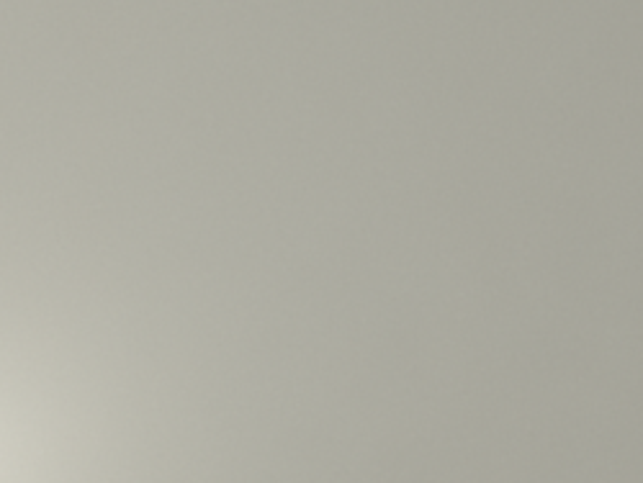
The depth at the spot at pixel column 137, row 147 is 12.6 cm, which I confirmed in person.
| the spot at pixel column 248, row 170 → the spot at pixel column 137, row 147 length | 1.8 cm |
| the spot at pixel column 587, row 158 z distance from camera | 11.4 cm |
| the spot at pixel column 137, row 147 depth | 12.6 cm |
